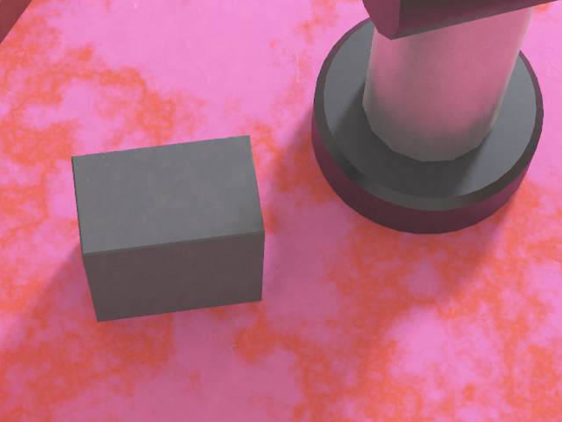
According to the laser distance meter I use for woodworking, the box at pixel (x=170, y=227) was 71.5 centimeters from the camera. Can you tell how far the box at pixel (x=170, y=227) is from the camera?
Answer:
71.5 centimeters.
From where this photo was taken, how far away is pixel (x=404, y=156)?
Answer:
About 78.9 centimeters.
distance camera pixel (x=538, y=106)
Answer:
About 80.4 centimeters.
